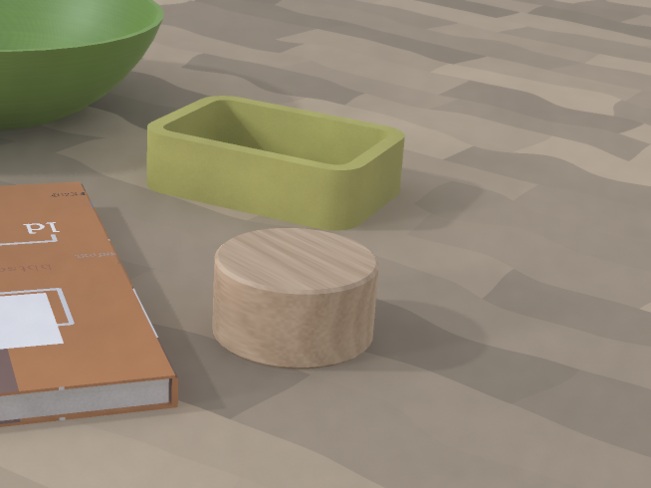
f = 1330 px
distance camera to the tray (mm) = 568
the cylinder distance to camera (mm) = 438
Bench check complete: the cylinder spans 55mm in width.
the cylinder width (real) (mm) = 55
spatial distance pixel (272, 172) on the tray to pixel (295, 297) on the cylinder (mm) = 140
